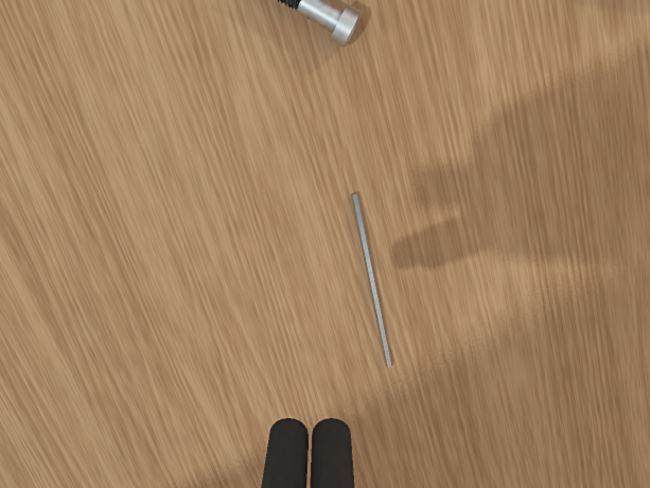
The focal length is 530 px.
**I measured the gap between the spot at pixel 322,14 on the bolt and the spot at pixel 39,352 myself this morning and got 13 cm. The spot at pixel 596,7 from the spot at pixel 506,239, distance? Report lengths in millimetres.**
63mm

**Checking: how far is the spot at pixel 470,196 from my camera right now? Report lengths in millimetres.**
149mm

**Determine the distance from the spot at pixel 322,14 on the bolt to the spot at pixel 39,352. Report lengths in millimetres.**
130mm

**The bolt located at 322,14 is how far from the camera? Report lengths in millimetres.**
128mm

